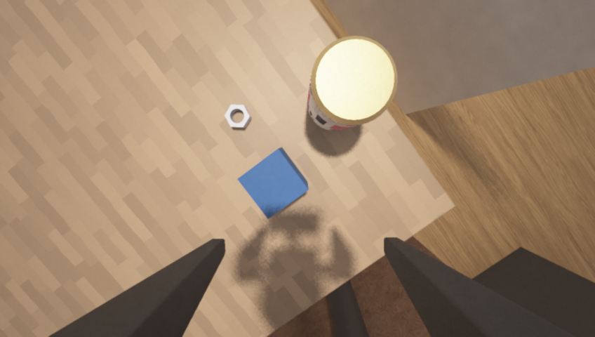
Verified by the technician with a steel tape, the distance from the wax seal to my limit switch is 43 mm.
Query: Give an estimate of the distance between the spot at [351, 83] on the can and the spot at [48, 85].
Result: Close to 370 mm.
